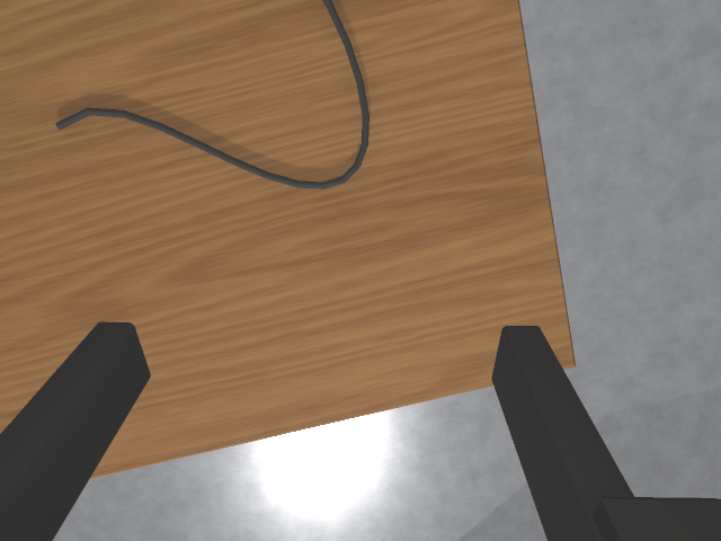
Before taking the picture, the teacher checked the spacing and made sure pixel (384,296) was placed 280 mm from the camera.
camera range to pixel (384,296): 280 mm
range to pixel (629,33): 804 mm
